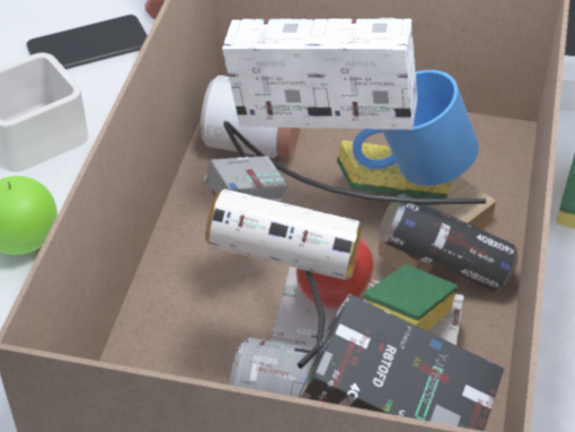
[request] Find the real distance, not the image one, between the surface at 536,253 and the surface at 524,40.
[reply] 37.6 centimeters
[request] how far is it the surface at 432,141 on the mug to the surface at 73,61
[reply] 52.4 centimeters
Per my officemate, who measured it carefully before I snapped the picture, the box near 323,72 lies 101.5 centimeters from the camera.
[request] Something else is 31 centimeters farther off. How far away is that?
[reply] 132.5 centimeters
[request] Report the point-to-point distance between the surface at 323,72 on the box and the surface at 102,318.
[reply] 29.2 centimeters
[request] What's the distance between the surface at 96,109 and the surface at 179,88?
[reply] 15.6 centimeters
